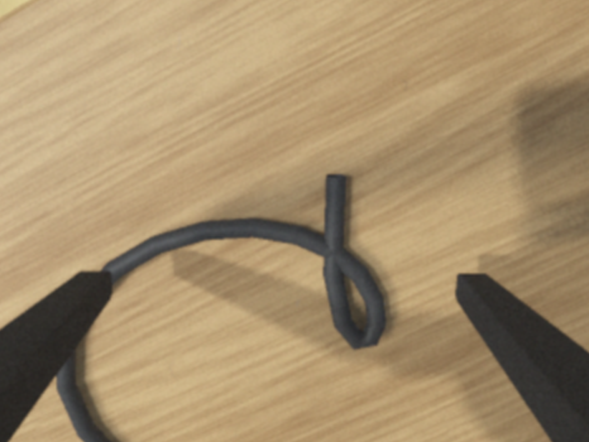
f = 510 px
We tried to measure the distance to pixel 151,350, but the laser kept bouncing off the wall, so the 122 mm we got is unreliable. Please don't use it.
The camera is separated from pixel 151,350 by 161 mm.
